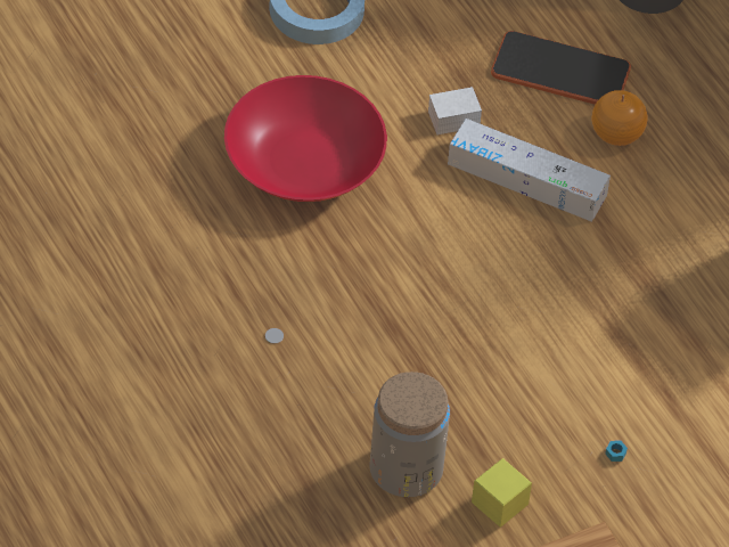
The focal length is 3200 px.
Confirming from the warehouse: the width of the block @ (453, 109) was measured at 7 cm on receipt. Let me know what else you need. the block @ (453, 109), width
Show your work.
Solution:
Actual span = 7.0 cm (from the question)
So the width is 7.0 cm.
